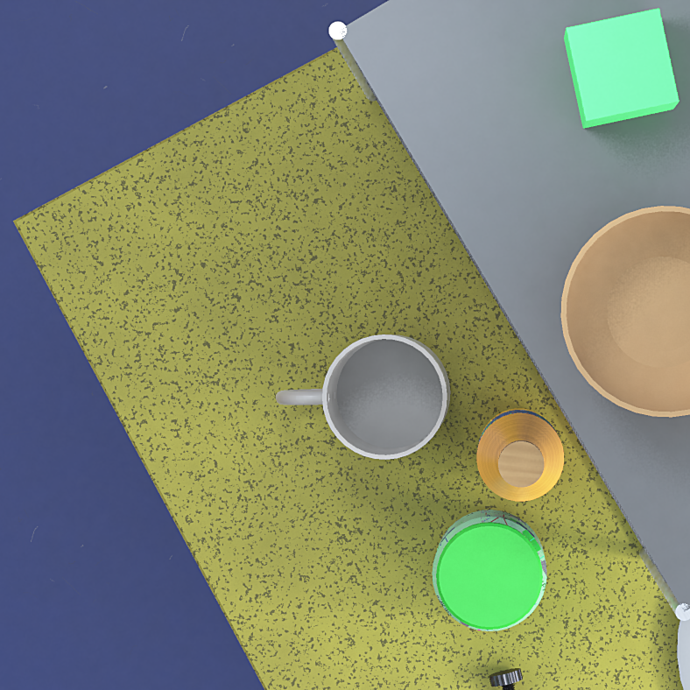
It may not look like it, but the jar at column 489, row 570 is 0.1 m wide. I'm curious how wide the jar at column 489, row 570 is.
0.1 m.
